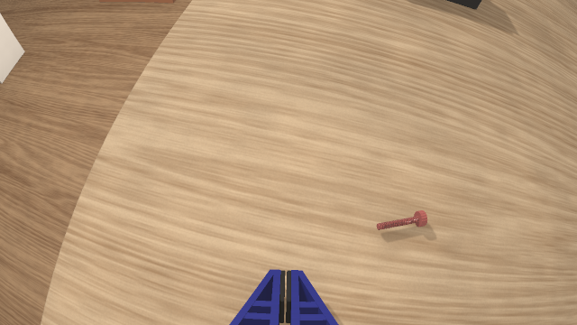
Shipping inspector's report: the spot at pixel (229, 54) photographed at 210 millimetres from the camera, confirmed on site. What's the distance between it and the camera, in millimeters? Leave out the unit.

210

